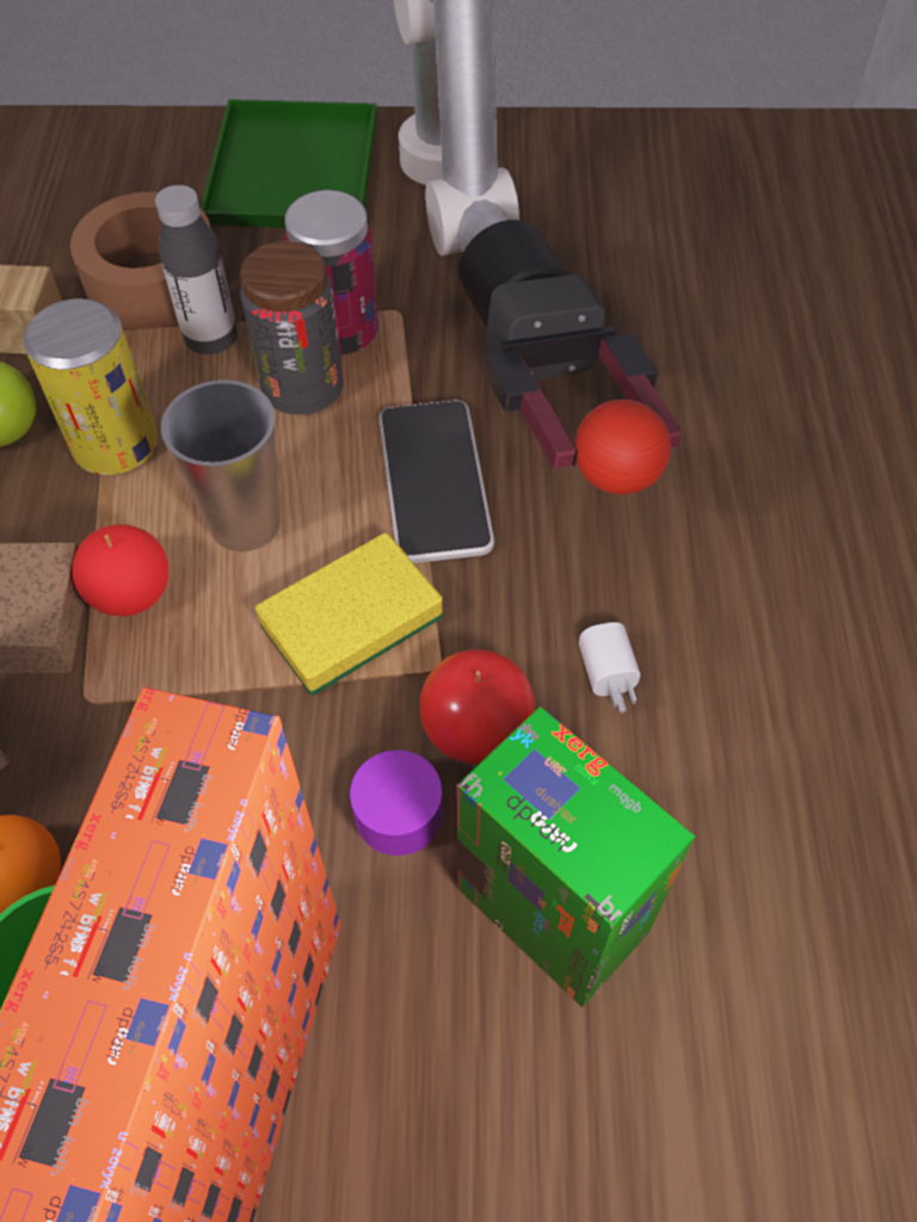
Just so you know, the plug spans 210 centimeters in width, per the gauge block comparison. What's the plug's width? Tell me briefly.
About 3.1 centimeters, going by the photo. Is 210 centimeters a typo?

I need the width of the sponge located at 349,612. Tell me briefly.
Around 7.4 centimeters, I'd say.

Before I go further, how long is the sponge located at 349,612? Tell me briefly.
About 11 centimeters, I think.

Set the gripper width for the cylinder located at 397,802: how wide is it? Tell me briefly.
I'd say 5.3 centimeters.

